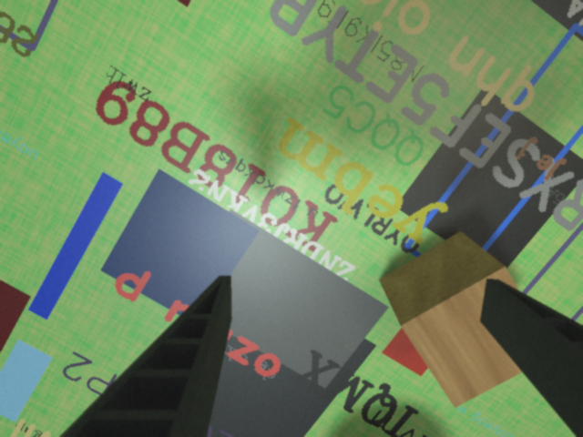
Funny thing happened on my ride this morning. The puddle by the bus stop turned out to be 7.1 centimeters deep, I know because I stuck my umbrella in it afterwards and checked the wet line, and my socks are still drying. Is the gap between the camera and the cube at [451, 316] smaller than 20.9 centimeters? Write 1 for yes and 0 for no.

1

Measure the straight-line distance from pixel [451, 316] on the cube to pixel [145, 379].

12 centimeters

